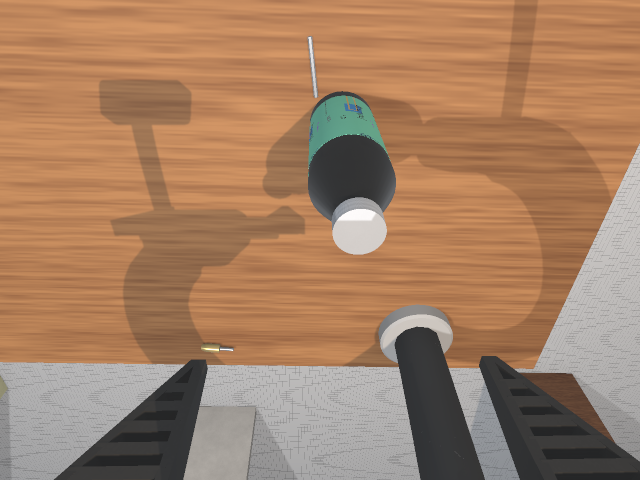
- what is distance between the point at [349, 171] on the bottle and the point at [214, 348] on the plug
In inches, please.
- Close to 14.6 inches.
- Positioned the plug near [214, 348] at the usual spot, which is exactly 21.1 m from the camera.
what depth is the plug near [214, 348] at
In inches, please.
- I think there's been a mix-up: it looks like 21.1 inches, not 21.1 m.
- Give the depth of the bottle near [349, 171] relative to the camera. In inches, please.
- Roughly 9.9 inches.
